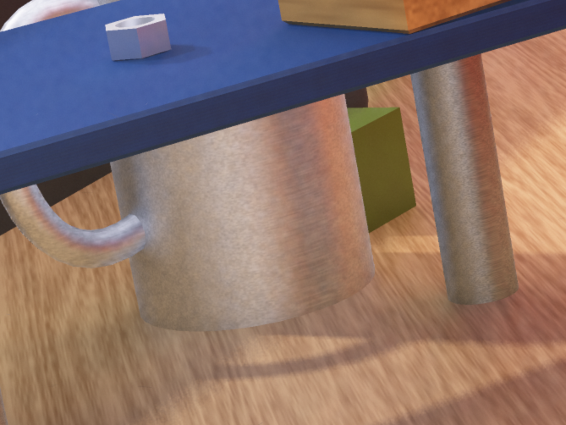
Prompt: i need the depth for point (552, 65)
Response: About 916 millimetres from the camera.

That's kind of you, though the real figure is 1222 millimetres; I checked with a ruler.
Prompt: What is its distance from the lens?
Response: You said it's 1222 millimetres.

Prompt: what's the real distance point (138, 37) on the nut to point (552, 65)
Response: I get 520 millimetres.

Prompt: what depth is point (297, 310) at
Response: 909 millimetres.

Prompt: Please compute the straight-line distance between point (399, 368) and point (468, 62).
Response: Straight line: 108 millimetres.

